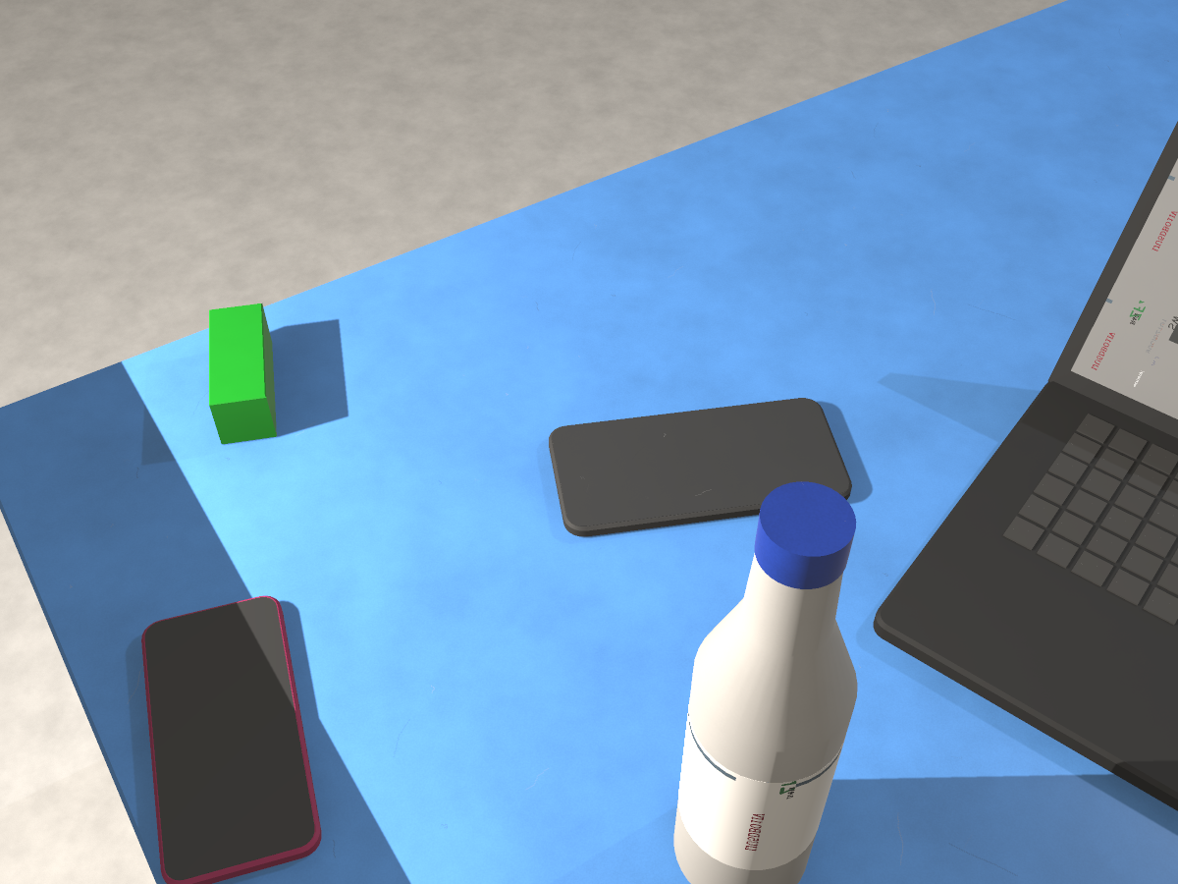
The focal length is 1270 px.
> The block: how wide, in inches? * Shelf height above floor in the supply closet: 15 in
1.4 in
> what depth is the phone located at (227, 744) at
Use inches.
23.3 in
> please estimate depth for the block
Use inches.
28.3 in
